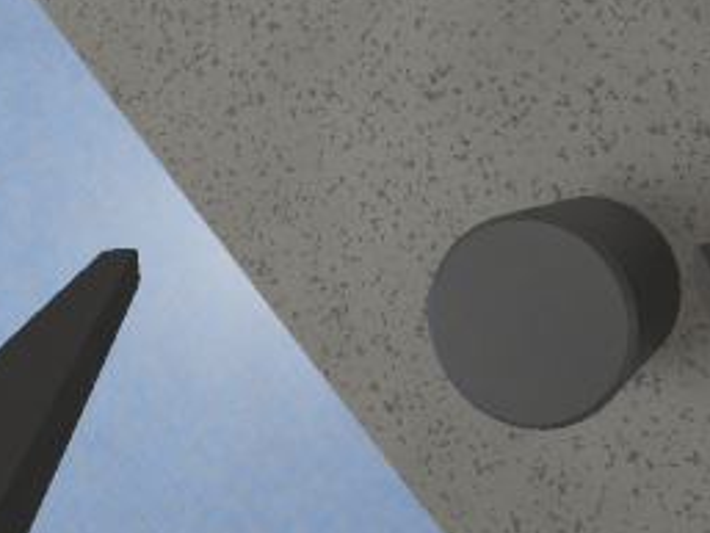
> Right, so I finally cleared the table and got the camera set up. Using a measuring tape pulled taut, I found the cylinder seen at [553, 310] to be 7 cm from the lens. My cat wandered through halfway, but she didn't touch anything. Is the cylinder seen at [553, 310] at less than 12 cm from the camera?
Yes
